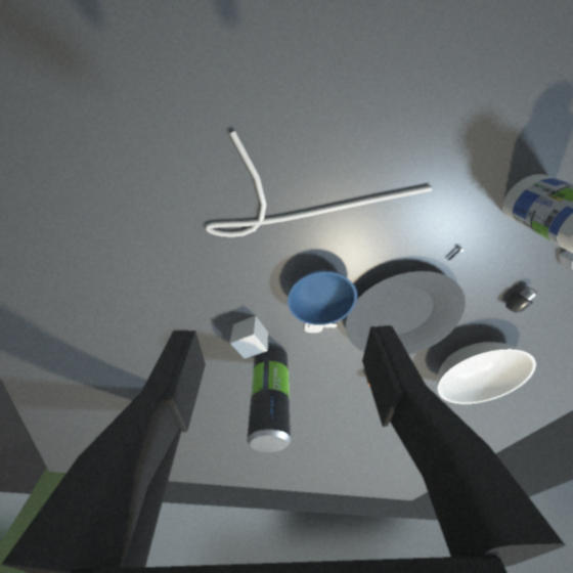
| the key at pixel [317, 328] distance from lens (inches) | 15 |
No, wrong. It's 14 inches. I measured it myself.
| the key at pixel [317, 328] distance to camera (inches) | 14 |
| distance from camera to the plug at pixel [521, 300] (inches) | 12 |
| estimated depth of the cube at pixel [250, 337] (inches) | 12 |
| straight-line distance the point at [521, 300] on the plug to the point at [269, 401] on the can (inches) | 13 |
